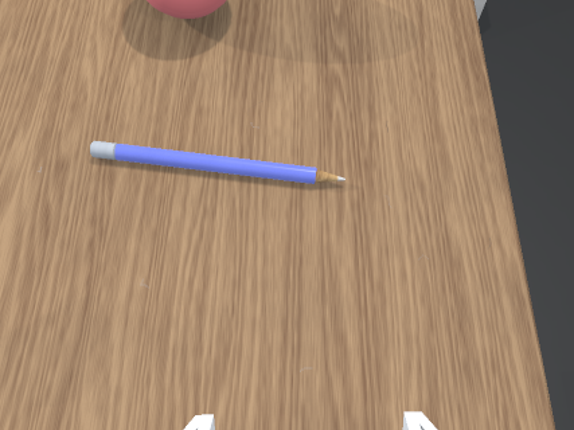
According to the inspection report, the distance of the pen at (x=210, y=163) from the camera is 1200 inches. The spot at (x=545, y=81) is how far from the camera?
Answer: 59.6 inches.
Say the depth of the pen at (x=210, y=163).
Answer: It looks closer to 12 inches, so I'd double-check that 1200 inches.
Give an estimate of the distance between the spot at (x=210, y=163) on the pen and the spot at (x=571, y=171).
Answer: 51.7 inches
